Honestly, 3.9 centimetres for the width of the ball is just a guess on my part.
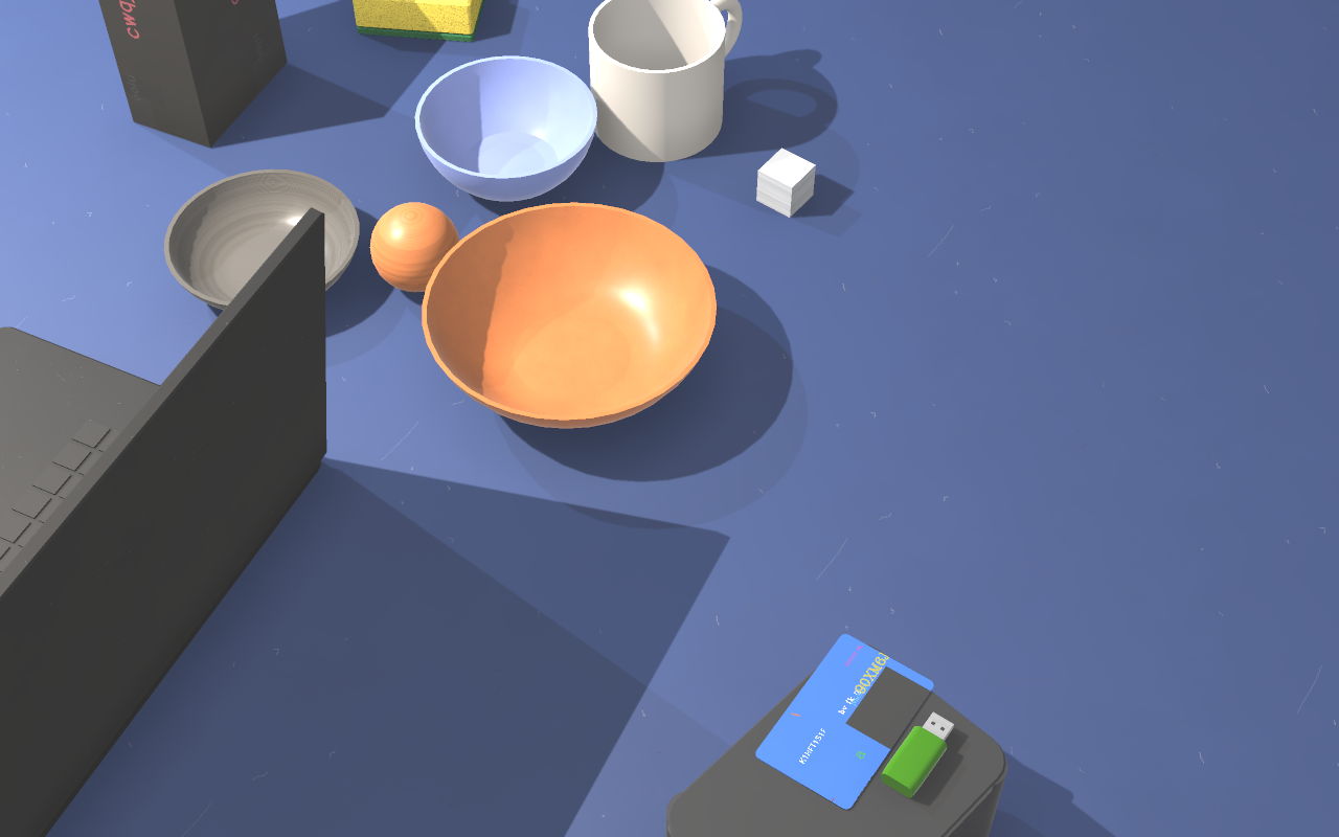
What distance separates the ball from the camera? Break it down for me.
True span: about 4.7 cm
Edges: (377, 221), (439, 263)
Apparent span = sqrt((439 - 377)^2 + (263 - 221)^2) = 75 px
Focal length: about 1880 px
Depth = focal length * true span / apparent span = 1880 * 4.7 / 75 = 117.8 cm
